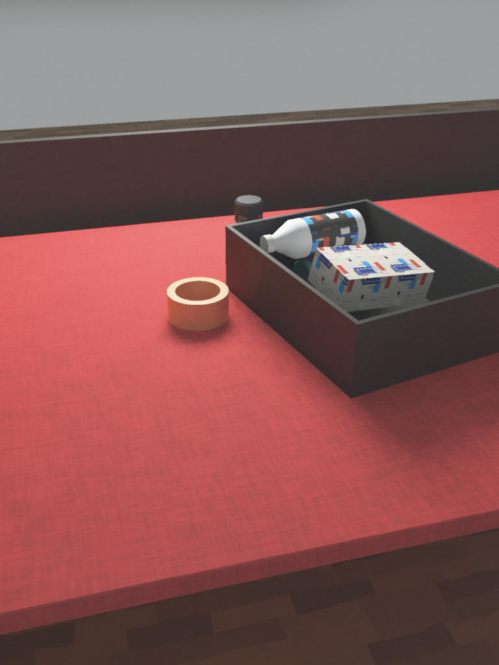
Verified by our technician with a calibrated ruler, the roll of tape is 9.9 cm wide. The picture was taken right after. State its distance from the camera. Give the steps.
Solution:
Physical size ≈ 9.9 cm (from the question)
Opposite edges: (167, 303), (228, 303)
Apparent size = 228 - 167 = 61 px
Focal length ≈ 770 px
Depth = focal length · physical size / apparent size = 770 · 9.9 / 61 = 125.0 cm
